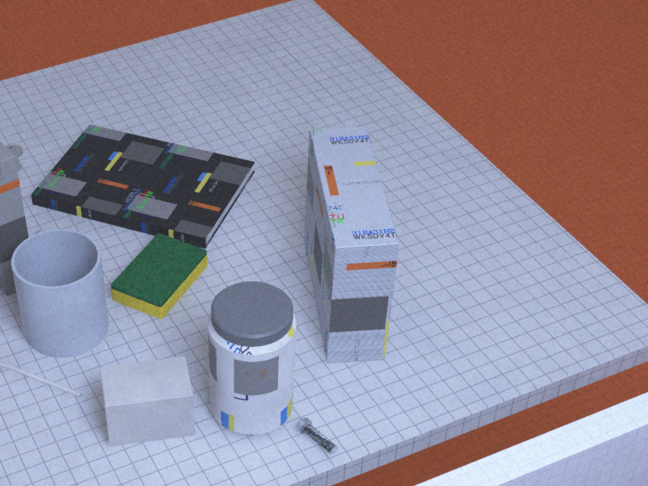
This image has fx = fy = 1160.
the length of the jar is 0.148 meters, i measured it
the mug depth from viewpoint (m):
1.155
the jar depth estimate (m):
1.034
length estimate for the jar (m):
0.148
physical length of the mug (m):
0.132
